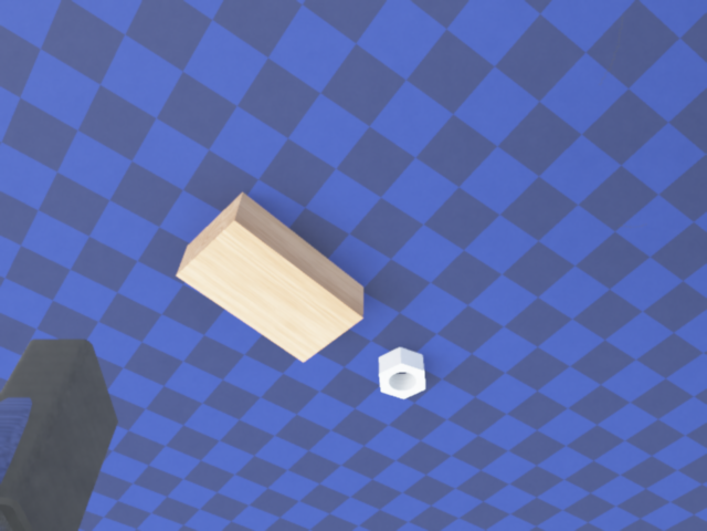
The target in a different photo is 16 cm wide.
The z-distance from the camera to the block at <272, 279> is 24 cm.
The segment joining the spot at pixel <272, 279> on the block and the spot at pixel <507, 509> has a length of 21 cm.
